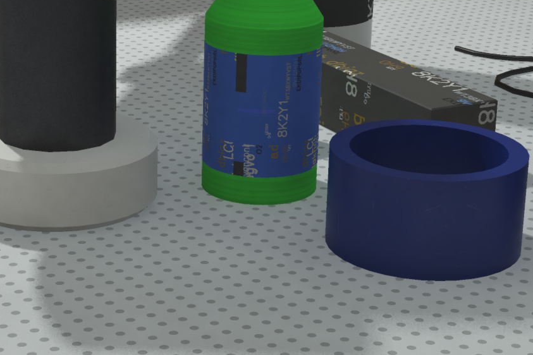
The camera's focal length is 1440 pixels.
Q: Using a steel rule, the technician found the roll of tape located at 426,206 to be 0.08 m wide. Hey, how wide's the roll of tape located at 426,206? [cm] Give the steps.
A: Real span ≈ 8.0 cm (from the question)
No estimate is needed, so the answer is 8.0 cm.
